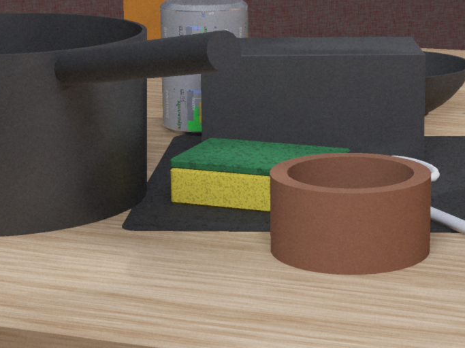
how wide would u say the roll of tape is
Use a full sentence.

The width across the roll of tape works out to 9.3 cm.

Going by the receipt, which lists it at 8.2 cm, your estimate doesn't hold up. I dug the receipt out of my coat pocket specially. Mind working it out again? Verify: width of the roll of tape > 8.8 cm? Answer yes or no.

no

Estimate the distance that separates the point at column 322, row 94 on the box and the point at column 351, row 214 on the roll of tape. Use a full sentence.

In the real scene, the point at column 322, row 94 on the box and the point at column 351, row 214 on the roll of tape are separated by 23.2 cm, point to point.

